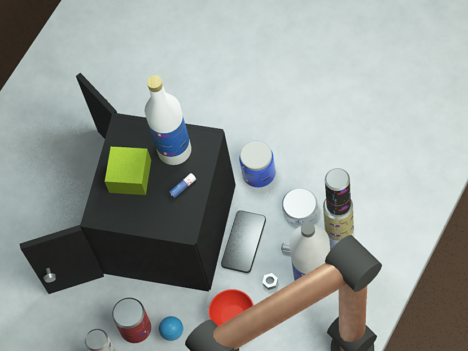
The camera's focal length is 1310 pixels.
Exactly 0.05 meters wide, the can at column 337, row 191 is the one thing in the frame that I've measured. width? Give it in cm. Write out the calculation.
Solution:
Actual size ≈ 5.0 cm (as stated)
No estimate is needed, so the answer is 5.0 cm.
